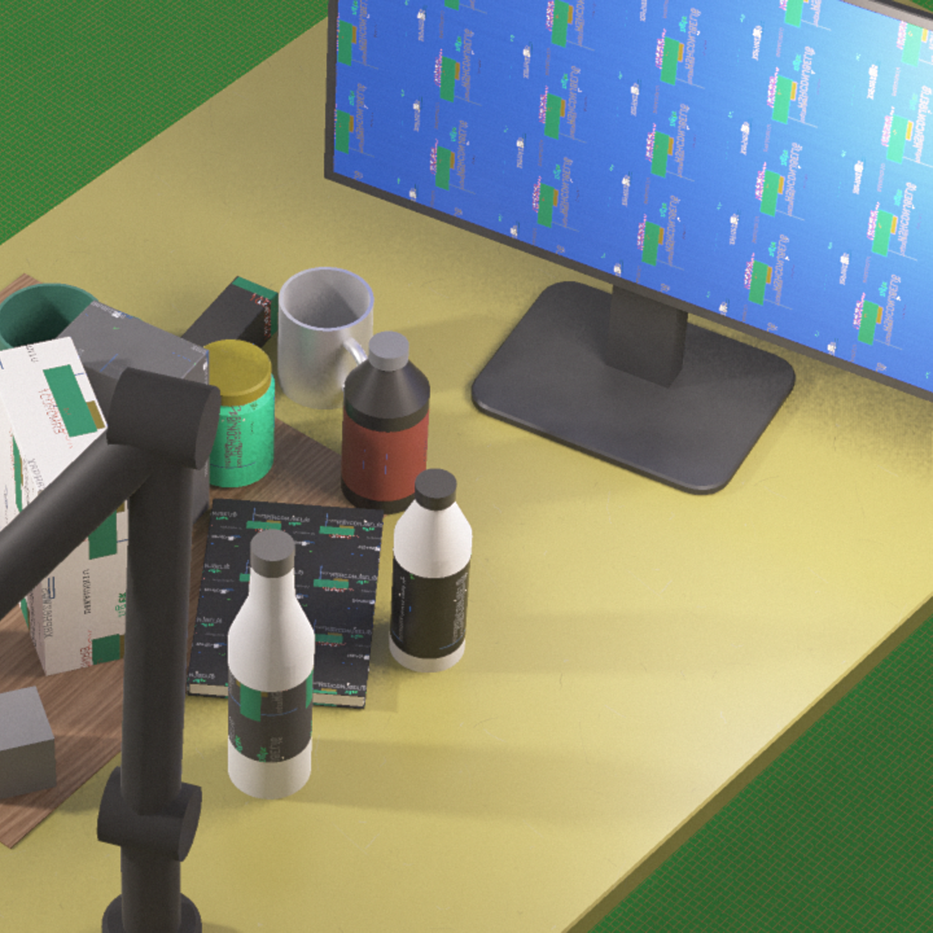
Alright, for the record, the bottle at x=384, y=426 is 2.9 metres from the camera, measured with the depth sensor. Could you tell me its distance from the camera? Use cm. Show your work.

Depth ≈ 290.0 cm, as given
There's nothing to calculate: the depth is 290.0 cm.
